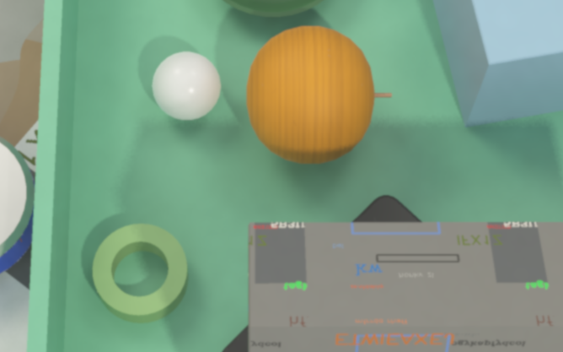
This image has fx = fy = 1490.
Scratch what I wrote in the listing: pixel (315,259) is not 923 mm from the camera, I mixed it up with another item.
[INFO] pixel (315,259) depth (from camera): 695 mm.
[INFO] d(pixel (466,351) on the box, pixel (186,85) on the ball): 254 mm.
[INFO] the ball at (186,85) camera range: 851 mm.
